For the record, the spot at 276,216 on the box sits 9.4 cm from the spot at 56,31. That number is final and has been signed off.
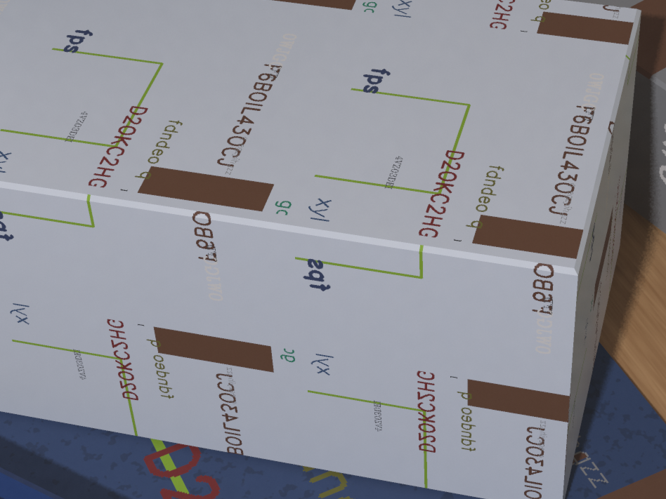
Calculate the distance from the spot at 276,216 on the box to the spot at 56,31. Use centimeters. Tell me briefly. The answer is 9.4 cm.
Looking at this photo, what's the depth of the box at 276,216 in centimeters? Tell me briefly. Depth: 38.3 cm.
